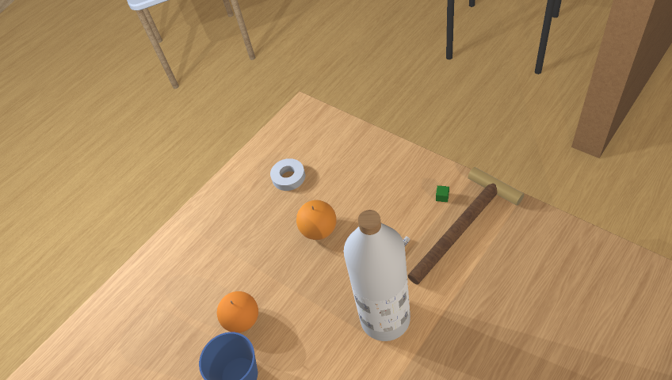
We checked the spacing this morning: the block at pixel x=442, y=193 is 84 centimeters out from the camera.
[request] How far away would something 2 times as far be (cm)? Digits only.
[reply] 168
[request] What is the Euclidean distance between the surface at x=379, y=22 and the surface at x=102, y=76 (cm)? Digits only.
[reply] 101
